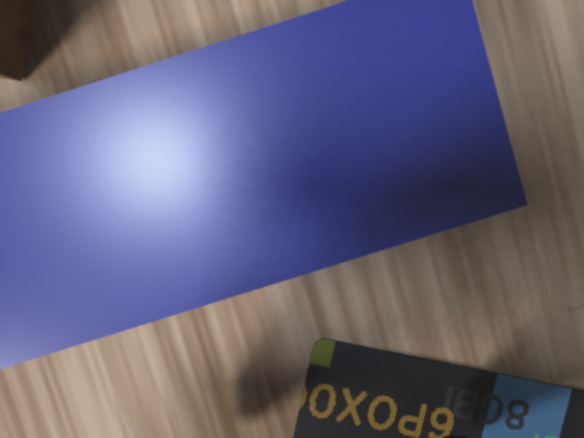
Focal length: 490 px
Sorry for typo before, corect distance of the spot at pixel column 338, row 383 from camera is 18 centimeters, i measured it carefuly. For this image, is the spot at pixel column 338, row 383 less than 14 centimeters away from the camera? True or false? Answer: false
